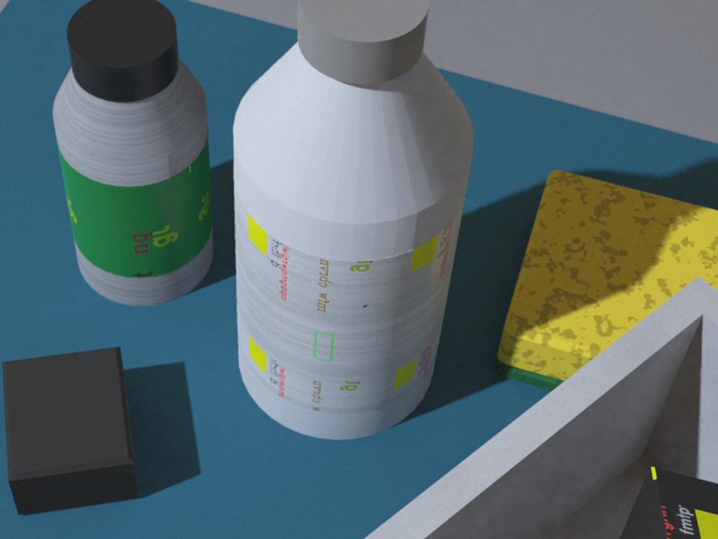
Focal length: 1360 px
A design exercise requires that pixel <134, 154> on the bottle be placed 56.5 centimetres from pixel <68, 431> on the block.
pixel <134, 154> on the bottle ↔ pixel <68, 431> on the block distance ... 8 centimetres.
